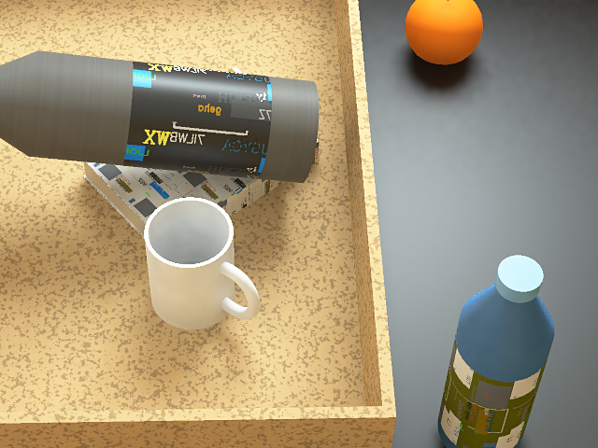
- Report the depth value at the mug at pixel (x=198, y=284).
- 104.6 cm
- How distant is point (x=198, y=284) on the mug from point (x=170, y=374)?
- 8.1 cm
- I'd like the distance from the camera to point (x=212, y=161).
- 109.7 cm
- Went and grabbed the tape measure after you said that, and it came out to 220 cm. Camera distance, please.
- 220 cm
